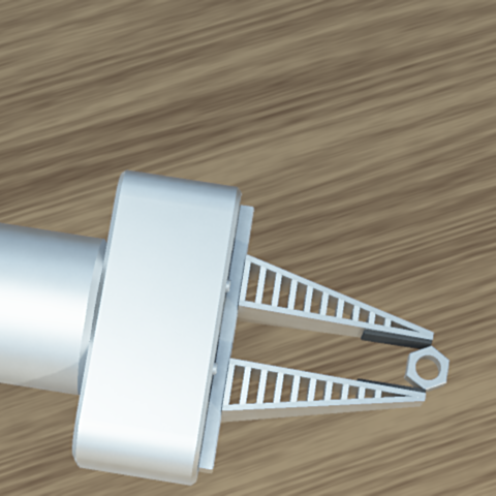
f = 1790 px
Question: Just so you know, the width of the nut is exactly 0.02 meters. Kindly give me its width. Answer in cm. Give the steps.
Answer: Physical size ≈ 2.0 cm (as stated)
Answer: 2.0 cm
